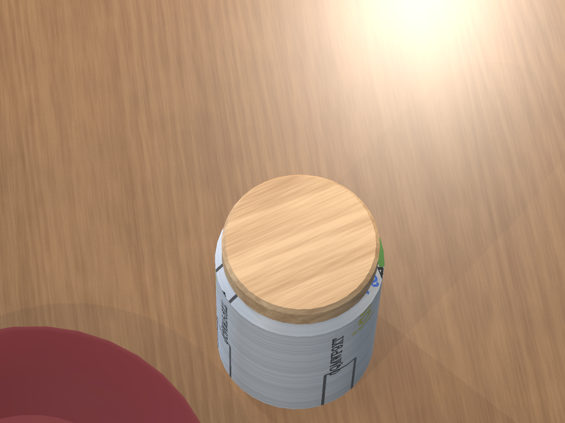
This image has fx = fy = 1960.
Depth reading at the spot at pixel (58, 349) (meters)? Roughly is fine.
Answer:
Maybe 1.06 metres.
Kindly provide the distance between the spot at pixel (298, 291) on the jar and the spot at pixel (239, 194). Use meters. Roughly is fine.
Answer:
~0.17 metres
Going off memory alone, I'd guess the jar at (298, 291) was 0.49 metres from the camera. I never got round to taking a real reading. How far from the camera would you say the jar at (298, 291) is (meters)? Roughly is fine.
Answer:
I'd say 0.97 metres.
